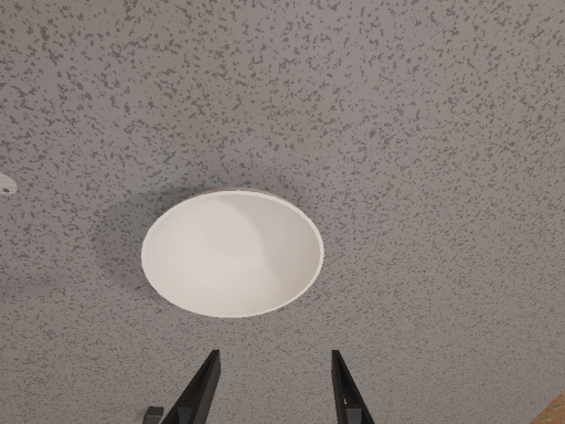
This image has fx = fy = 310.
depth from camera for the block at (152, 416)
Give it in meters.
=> 0.464 meters
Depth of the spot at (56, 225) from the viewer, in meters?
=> 0.264 meters
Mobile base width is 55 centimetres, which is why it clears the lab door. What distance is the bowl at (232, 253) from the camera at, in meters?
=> 0.297 meters
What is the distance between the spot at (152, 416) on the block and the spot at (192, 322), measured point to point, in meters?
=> 0.207 meters
